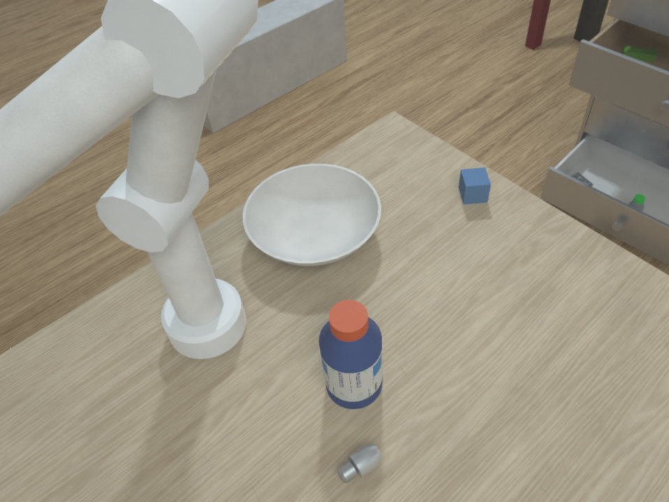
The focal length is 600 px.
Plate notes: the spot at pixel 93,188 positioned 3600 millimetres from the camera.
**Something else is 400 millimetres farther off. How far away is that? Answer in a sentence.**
It works out to 4000 millimetres.

